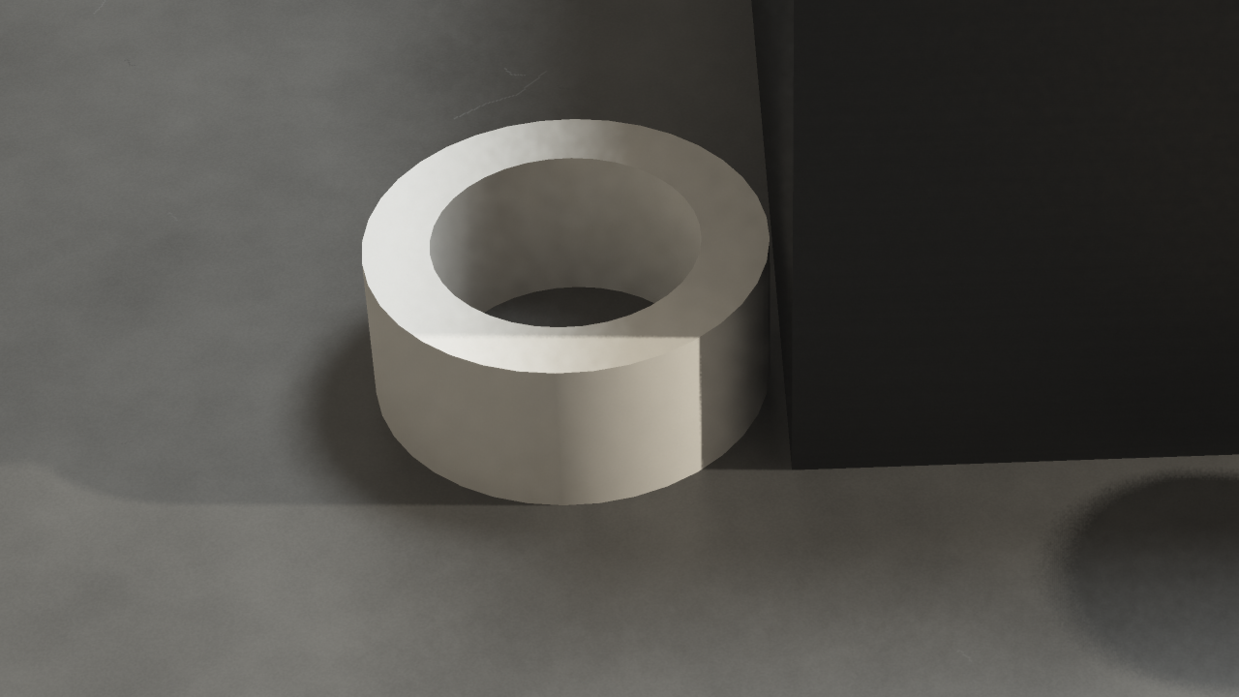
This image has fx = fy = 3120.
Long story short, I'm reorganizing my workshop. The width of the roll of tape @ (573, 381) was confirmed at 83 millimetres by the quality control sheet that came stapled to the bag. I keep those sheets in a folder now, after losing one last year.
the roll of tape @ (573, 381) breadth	83 millimetres
